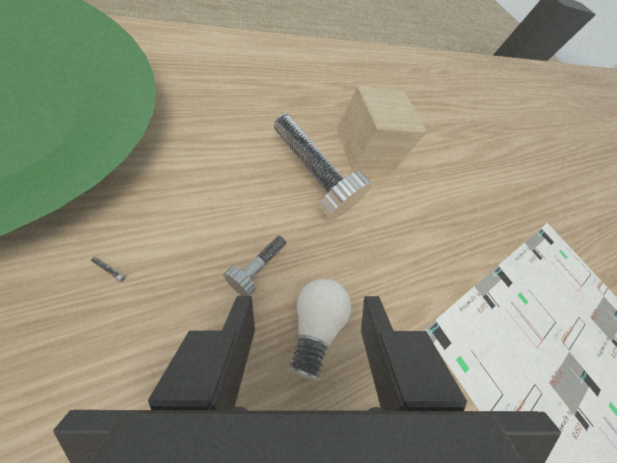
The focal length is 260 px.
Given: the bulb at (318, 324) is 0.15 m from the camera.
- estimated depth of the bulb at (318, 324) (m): 0.15
